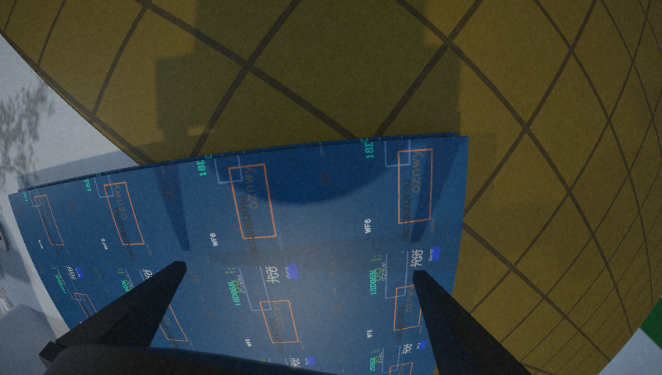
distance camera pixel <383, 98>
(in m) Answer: It's roughly 0.093 m from the lens.
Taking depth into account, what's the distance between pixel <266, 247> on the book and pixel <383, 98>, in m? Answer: The distance is about 0.065 m.
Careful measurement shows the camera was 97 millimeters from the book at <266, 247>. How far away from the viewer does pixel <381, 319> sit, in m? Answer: The camera is 0.112 m from pixel <381, 319>.
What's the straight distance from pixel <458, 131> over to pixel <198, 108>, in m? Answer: It comes to 0.094 m.
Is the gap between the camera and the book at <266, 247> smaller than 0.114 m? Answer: yes
